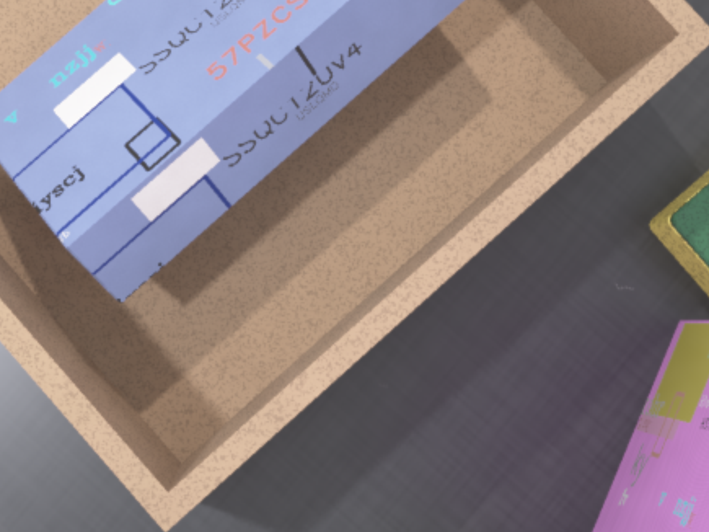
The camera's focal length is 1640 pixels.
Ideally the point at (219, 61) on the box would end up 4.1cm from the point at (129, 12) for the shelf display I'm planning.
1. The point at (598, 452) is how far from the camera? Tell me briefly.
69.9cm.
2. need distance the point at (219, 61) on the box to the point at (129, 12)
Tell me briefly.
approx 6cm
